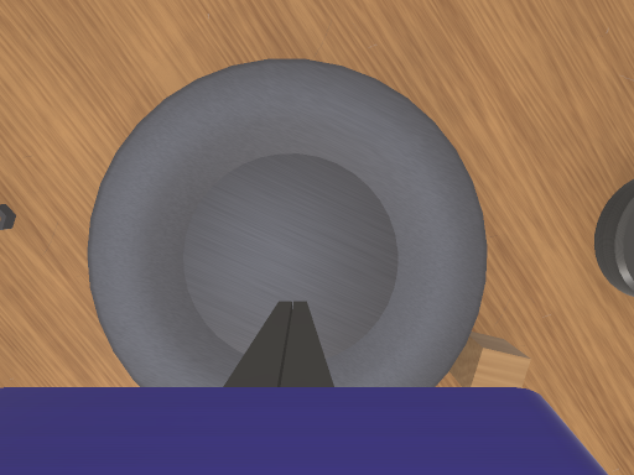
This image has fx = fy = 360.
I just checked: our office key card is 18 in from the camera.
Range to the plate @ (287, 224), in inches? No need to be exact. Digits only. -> 9
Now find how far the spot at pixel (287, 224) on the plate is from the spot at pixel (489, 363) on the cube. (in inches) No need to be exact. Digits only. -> 6
